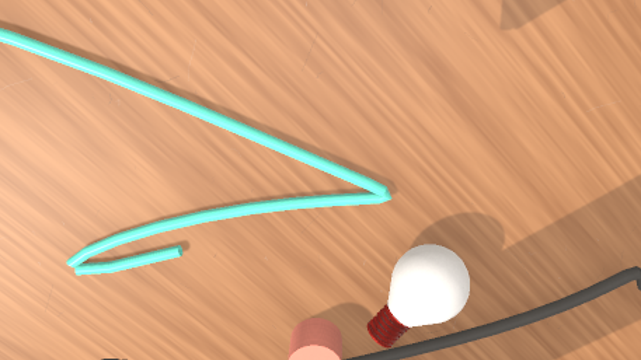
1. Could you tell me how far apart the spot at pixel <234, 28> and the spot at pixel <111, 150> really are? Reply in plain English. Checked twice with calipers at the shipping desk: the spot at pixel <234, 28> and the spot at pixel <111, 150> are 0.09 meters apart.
Straight line: 0.09 meters.
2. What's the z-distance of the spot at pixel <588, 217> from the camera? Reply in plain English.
Depth: 0.315 meters.
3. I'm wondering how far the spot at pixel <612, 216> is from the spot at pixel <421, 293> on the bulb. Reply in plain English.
It comes to 0.115 meters.
